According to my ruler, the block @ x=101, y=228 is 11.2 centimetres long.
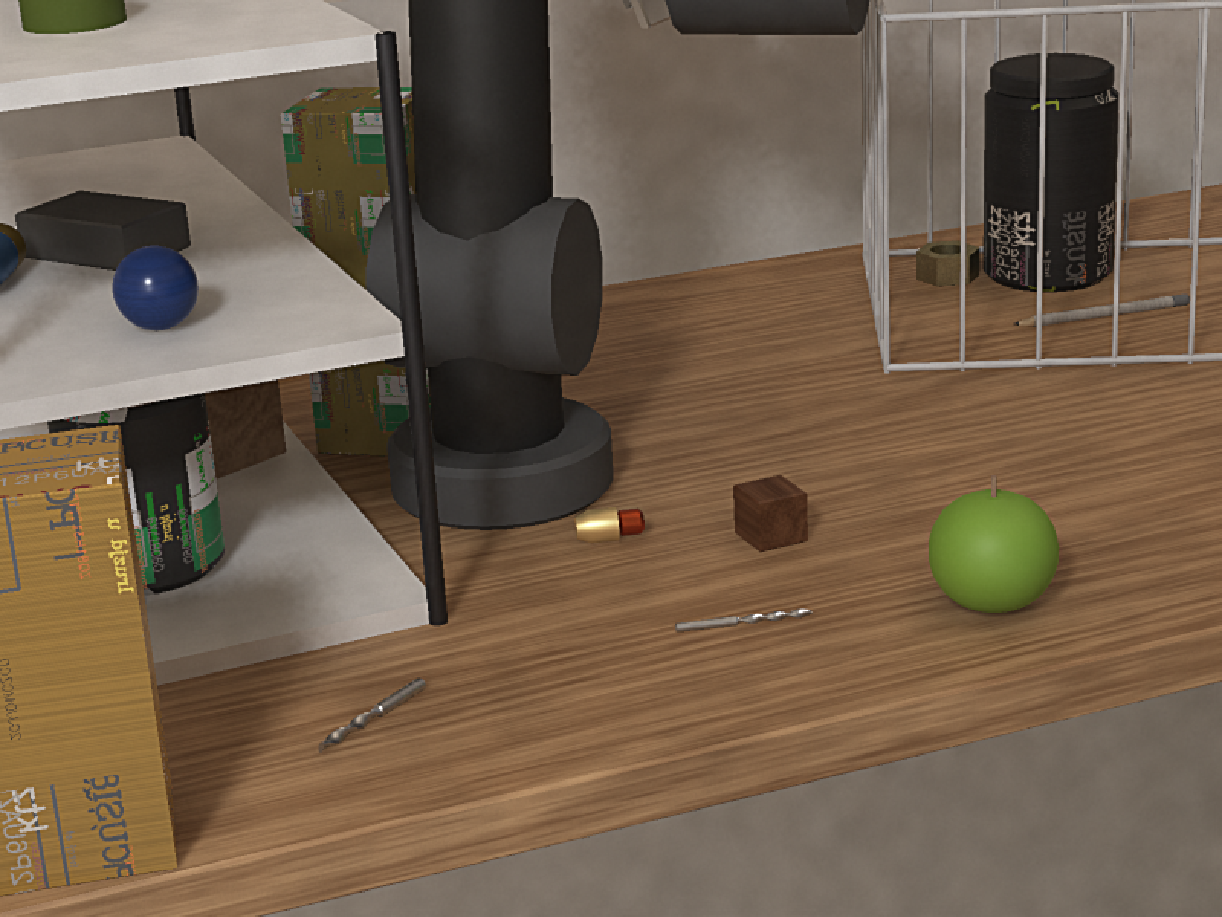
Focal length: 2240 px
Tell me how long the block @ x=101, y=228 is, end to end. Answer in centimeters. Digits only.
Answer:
11.2
